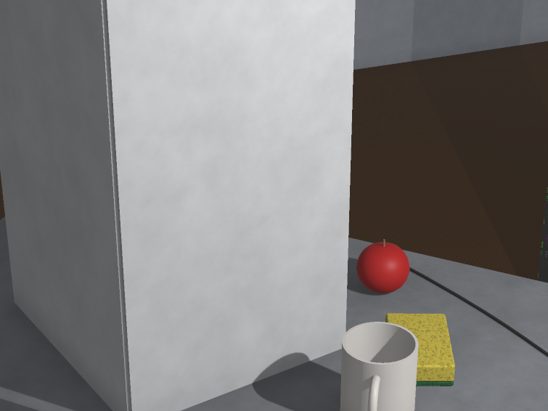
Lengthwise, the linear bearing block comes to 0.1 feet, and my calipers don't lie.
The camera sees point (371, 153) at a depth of 13.2 feet.
